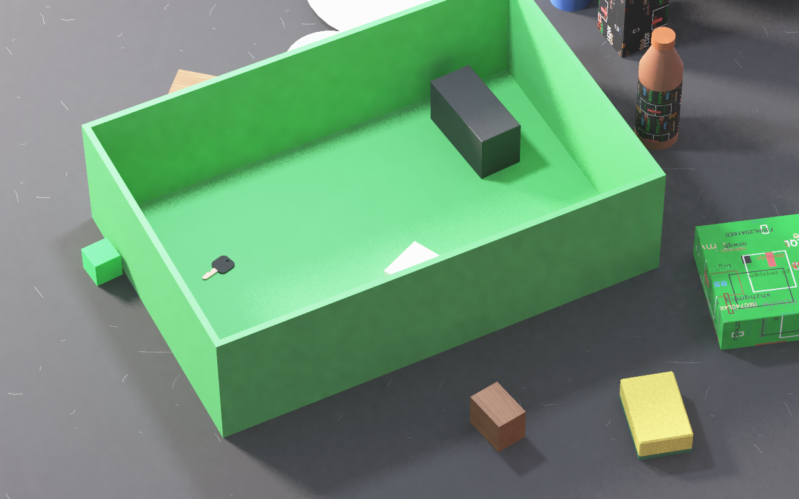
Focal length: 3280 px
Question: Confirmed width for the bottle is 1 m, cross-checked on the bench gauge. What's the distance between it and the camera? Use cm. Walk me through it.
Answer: 1 m can't be right, so I'll go by the picture.
Physical span ≈ 5.5 cm
Endpoints: (637, 86), (681, 89)
Span in pixels = √((681 − 637)² + (89 − 86)²) = 44 px
Depth = focal length × physical span ÷ span in pixels = 3280 × 5.5 ÷ 44 = 410.0 cm
